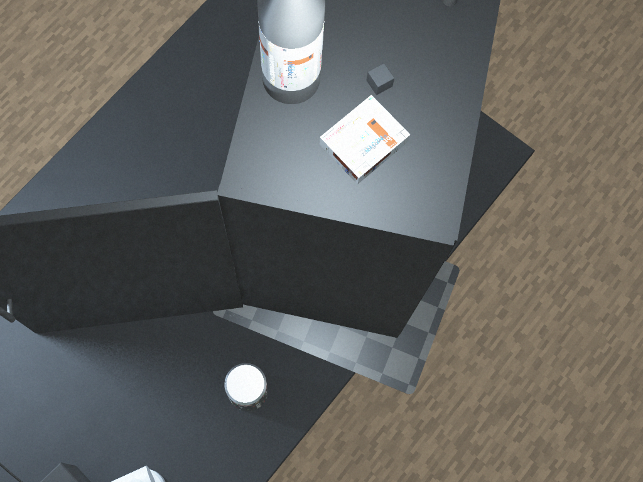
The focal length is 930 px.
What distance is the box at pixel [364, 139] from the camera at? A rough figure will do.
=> The camera is 117 cm from the box at pixel [364, 139].
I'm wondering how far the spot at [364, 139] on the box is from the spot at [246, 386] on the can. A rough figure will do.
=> ~63 cm
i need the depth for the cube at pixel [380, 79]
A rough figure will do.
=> 119 cm from the camera.
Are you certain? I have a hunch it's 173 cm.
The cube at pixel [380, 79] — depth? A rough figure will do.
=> The camera is 119 cm from the cube at pixel [380, 79].
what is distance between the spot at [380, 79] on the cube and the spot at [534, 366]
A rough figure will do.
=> The distance is about 170 cm.
